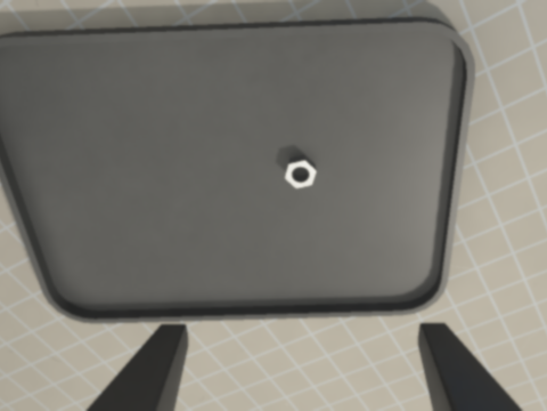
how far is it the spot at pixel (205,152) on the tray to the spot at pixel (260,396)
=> Approx. 17.5 centimetres.
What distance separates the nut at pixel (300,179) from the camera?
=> Approx. 25.4 centimetres.
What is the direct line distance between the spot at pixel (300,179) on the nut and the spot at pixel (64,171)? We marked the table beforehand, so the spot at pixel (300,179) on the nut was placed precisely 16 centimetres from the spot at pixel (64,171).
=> 16 centimetres.
